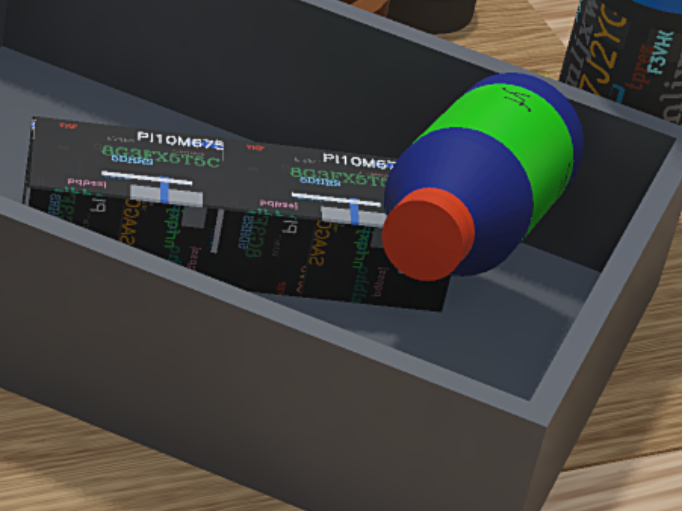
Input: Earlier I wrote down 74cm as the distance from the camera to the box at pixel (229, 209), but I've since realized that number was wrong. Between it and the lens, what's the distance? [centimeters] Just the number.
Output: 99.3
